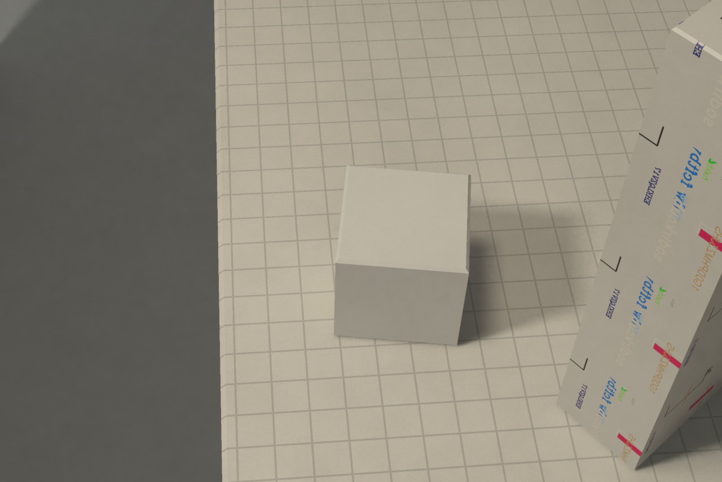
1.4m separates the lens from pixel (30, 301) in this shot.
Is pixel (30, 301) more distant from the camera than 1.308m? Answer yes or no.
yes
